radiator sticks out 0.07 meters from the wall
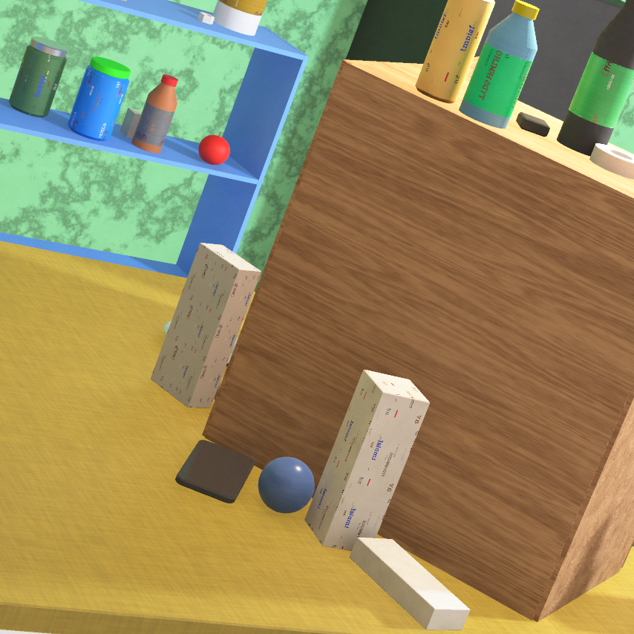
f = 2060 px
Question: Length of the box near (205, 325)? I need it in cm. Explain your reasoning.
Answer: Depth ≈ 265.6 cm
Endpoints: (177, 399), (232, 252)
Apparent size = √((232 − 177)² + (399 − 252)²) = 157 px
True size = depth × apparent size ÷ focal length = 265.6 × 157 ÷ 2060 = 20.2 cm
